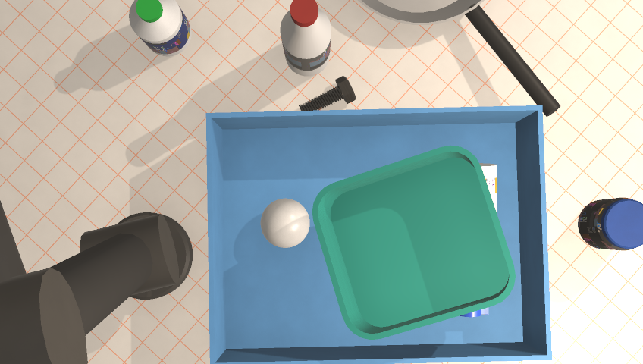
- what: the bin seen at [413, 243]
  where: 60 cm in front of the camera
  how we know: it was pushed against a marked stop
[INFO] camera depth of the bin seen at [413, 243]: 60 cm
